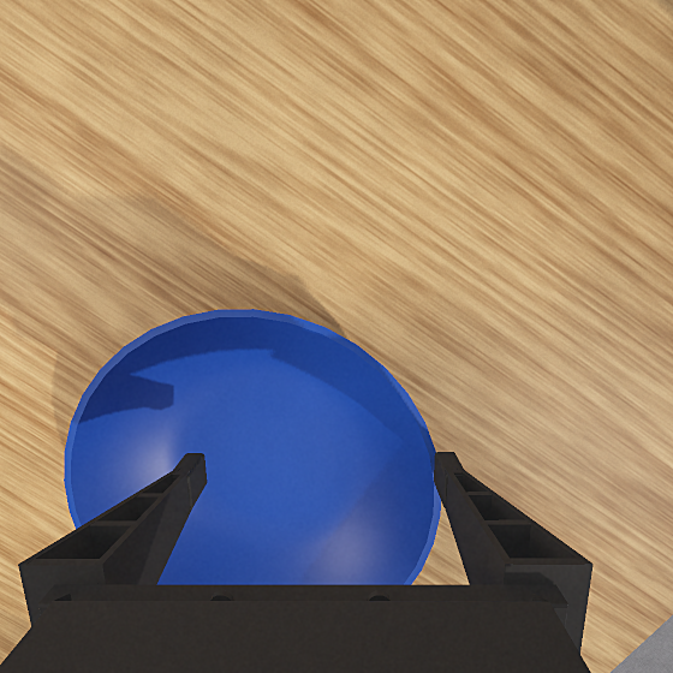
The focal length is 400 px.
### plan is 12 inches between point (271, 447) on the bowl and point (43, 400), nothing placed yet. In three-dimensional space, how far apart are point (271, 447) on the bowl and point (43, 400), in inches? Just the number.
4.7

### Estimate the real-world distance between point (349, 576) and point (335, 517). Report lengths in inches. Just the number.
1

